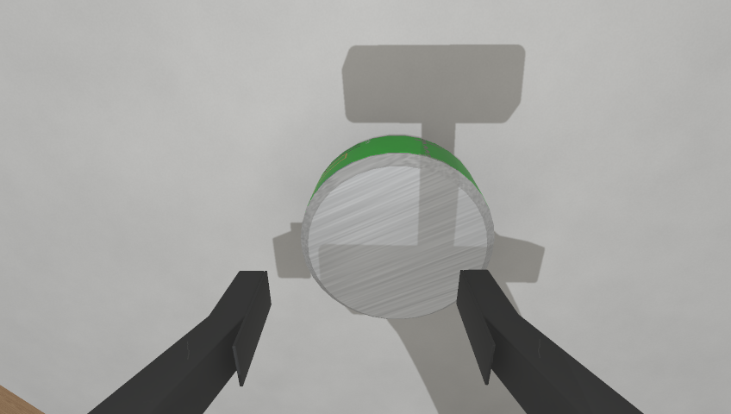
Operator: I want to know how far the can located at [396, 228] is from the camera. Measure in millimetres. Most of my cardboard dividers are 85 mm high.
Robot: It's 156 mm away.
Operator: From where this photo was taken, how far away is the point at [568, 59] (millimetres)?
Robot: Somewhere near 156 mm.
